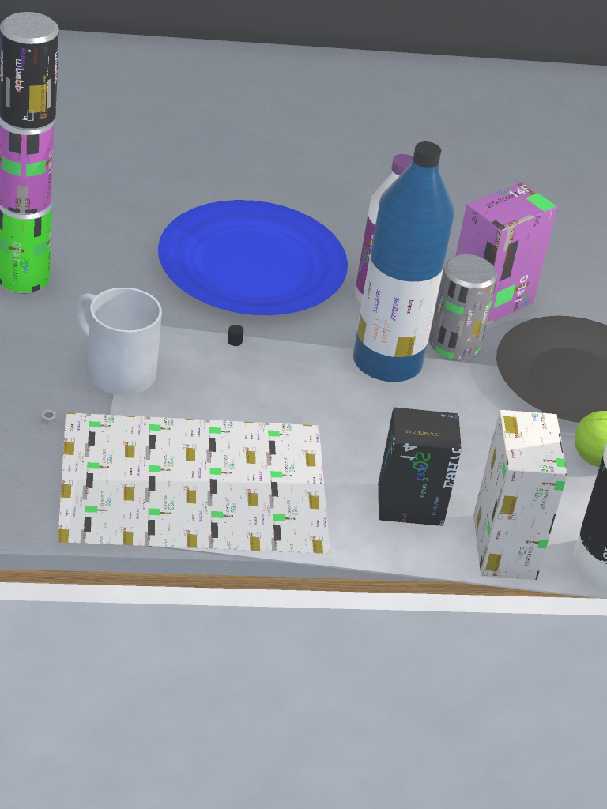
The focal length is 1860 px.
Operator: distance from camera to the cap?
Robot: 2.28 metres.
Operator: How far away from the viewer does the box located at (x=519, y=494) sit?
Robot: 1.96 metres.
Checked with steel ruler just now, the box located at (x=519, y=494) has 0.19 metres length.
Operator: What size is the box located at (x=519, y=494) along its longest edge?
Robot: 0.19 metres.
